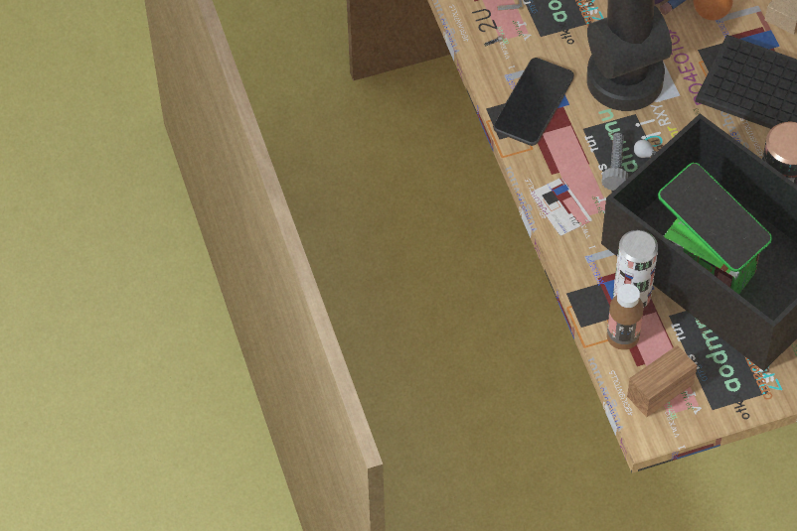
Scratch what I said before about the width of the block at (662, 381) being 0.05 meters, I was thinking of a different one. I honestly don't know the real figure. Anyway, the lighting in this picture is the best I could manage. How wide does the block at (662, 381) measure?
0.06 meters

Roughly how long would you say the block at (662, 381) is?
0.1 meters

